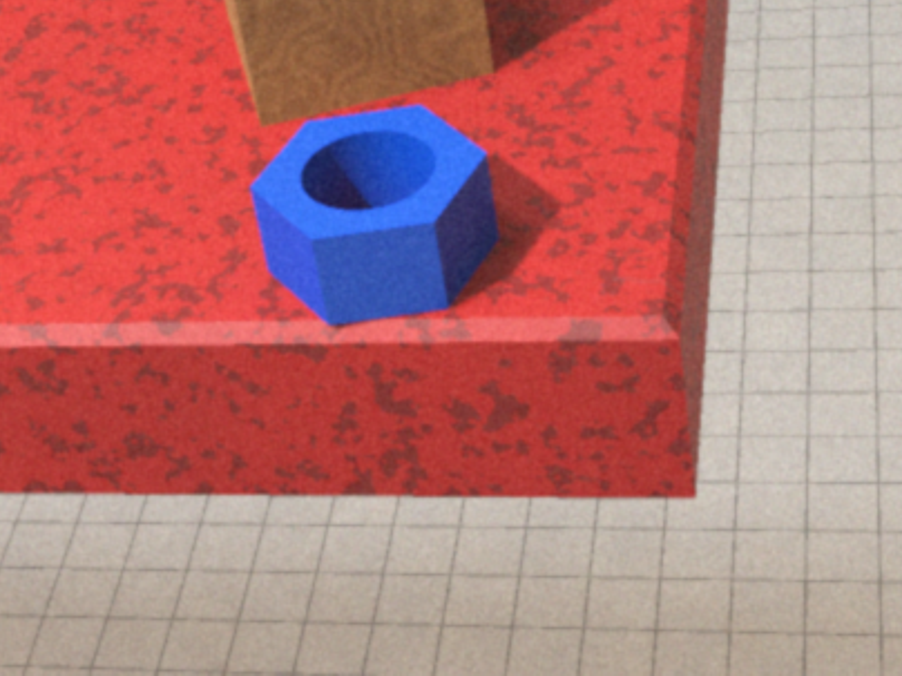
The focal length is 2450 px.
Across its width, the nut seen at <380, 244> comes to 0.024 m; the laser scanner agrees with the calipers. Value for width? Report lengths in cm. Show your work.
Real size: about 2.4 cm (from the question)
So the width is 2.4 cm.
